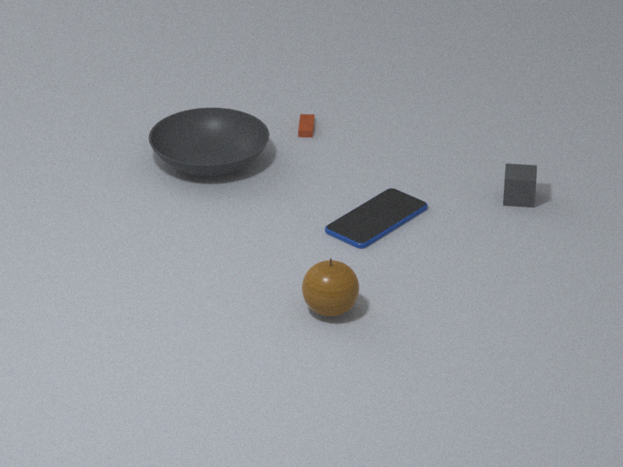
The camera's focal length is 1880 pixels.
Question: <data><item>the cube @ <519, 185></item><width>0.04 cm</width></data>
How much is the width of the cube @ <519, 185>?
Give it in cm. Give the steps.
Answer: 0.04 cm can't be right, so I'll go by the picture.
Depth ≈ 252.0 cm
Edge pixels: (504, 184), (535, 186)
Span in pixels = √((535 − 504)² + (186 − 184)²) = 31 px
Actual span = depth × span in pixels / focal length = 252.0 × 31 / 1880 = 4.2 cm
